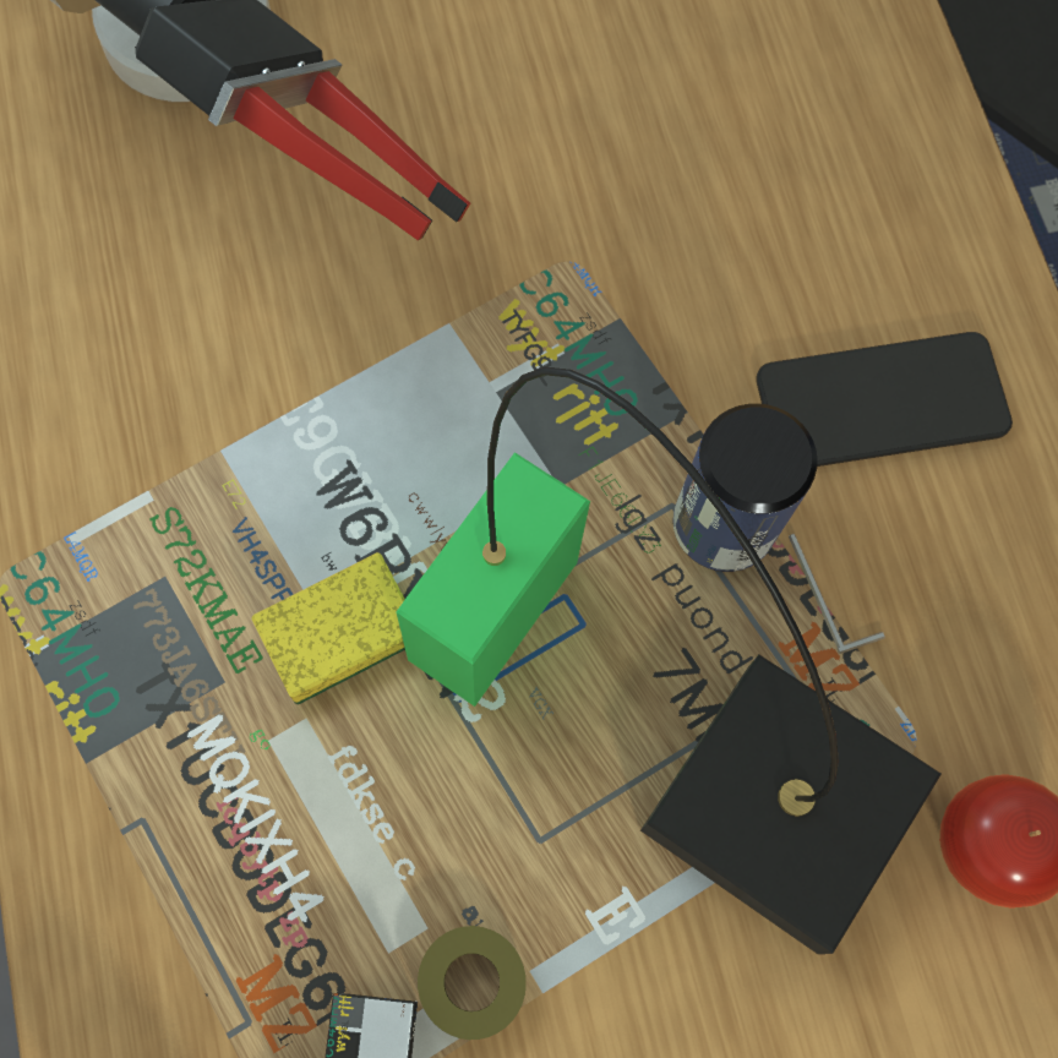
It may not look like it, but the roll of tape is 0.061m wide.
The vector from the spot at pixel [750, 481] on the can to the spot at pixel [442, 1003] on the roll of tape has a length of 0.339m.
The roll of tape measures 0.061m across.
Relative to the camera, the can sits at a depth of 0.752m.
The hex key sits 0.849m from the camera.
